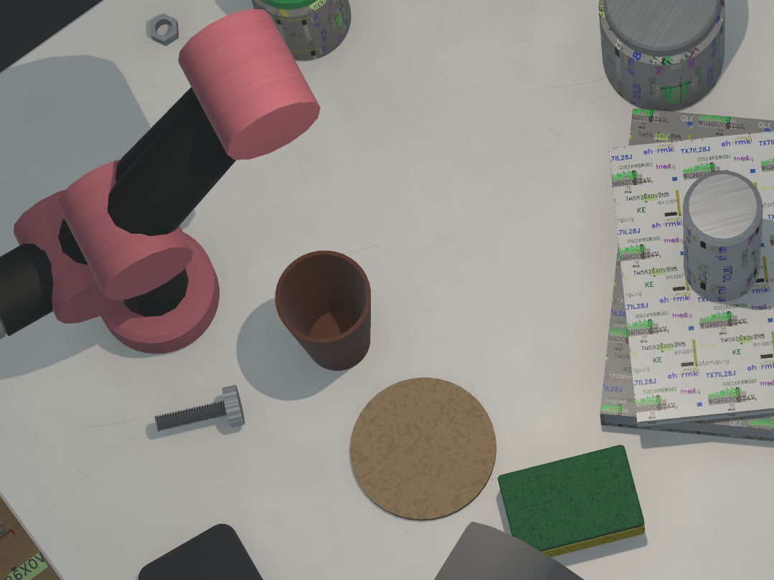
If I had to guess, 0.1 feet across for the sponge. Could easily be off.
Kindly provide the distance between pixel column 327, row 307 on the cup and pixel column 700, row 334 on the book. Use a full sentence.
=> A string stretched from pixel column 327, row 307 on the cup to pixel column 700, row 334 on the book would measure 0.9 feet.
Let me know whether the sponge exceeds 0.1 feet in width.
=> Yep
